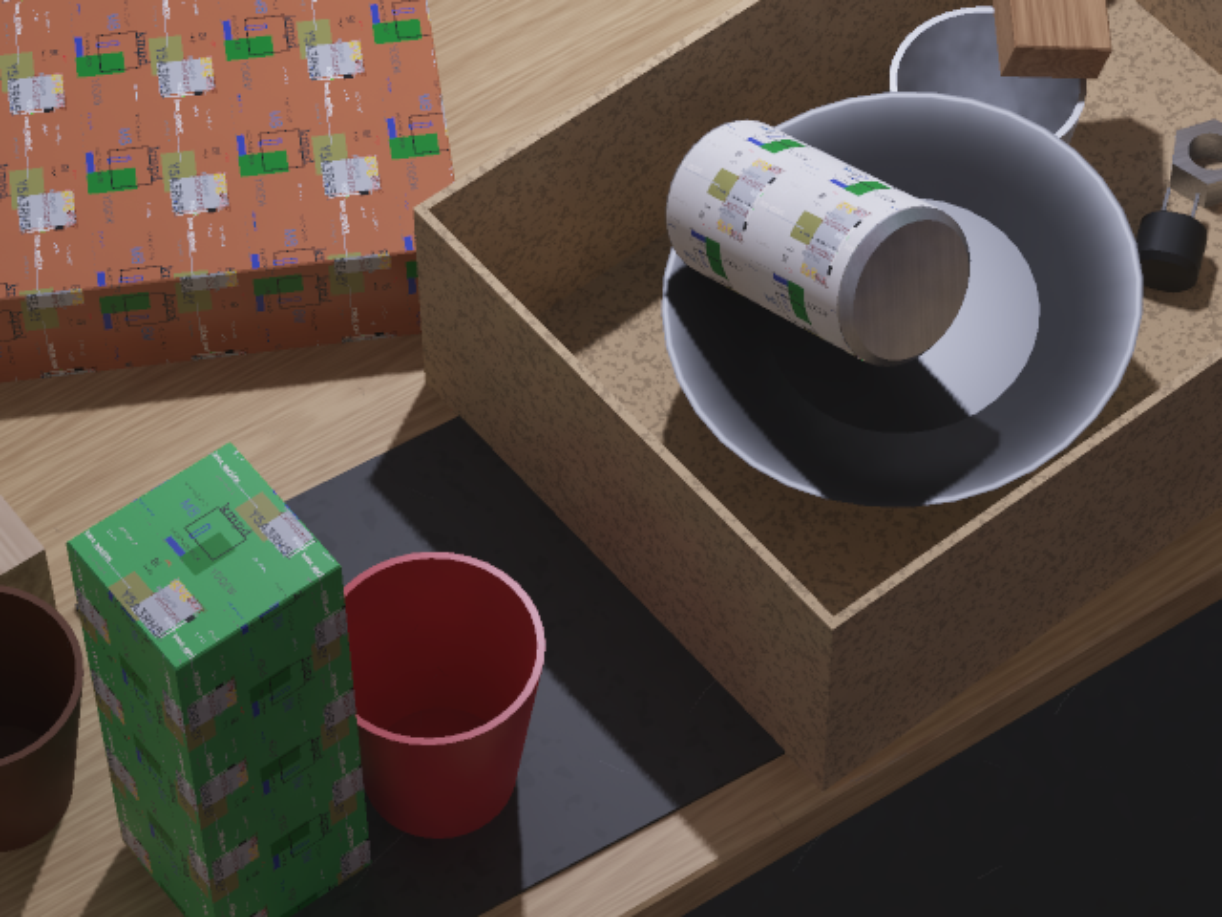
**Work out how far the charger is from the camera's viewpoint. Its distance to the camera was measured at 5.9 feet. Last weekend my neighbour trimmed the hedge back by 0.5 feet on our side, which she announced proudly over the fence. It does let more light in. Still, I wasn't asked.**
5.9 feet

